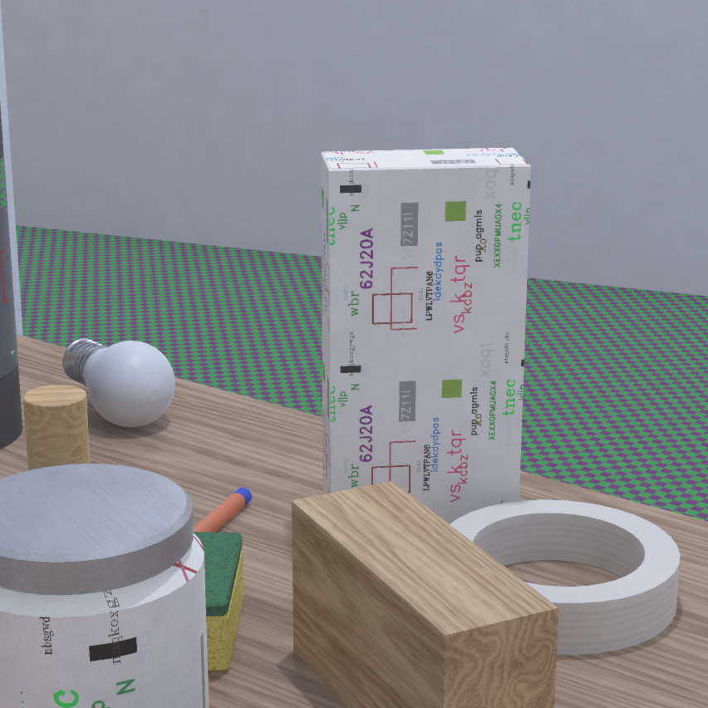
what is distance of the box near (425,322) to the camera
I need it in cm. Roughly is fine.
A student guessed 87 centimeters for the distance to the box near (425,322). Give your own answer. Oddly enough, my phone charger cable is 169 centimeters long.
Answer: 78 centimeters
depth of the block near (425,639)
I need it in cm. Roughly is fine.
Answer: 60 centimeters
